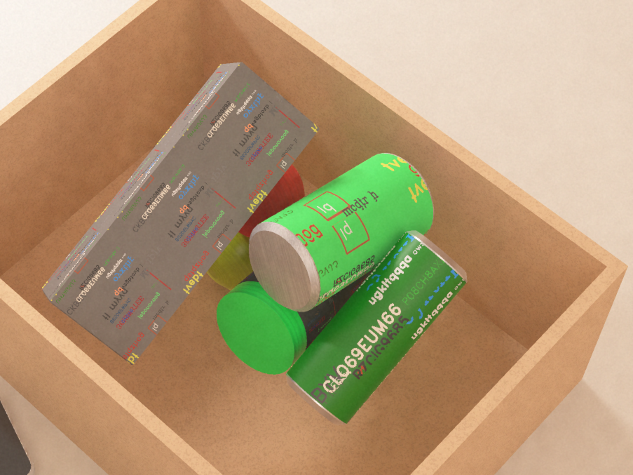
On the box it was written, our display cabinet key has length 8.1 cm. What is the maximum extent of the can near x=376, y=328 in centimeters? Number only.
13.3

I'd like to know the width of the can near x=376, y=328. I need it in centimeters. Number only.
5.2

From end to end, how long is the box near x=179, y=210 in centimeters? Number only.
20.3

